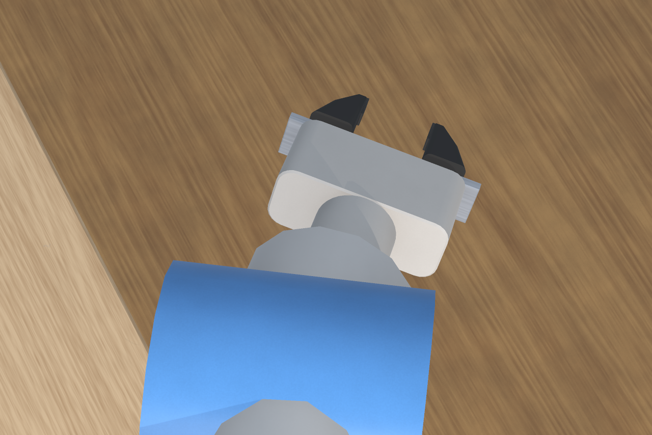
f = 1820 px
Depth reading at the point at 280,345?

755 millimeters.

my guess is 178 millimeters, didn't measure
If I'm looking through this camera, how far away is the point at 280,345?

755 millimeters.

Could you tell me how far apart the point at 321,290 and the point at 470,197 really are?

172 millimeters.

